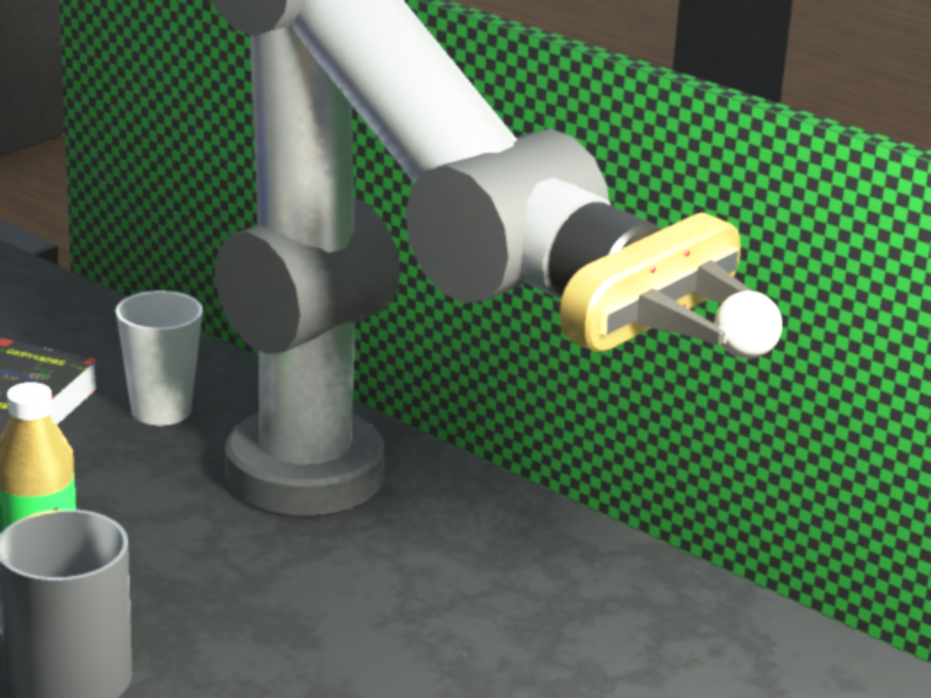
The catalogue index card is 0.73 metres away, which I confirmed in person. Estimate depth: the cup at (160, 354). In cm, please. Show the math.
Real span ≈ 5.9 cm
Endpoints: (124, 357), (195, 357)
Span in pixels = 195 − 124 = 71 px
Focal length ≈ 2180 px
Distance = focal length × real span ÷ span in pixels = 2180 × 5.9 ÷ 71 = 181.2 cm
